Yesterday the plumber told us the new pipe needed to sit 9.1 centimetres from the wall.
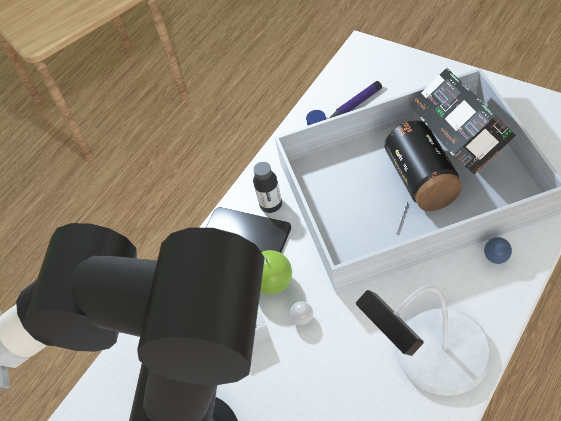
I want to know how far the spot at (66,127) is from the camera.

roughly 249.2 centimetres

